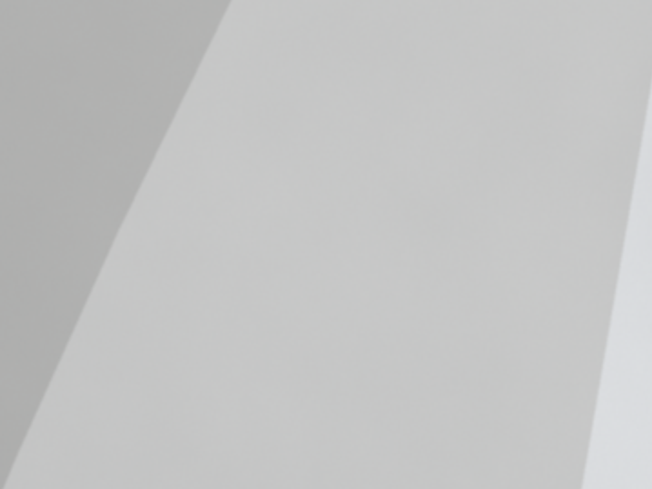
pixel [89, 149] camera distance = 221 mm
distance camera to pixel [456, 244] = 212 mm
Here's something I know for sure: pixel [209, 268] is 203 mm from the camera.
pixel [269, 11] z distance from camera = 196 mm
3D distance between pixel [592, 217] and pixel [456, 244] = 23 mm
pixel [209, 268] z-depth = 203 mm
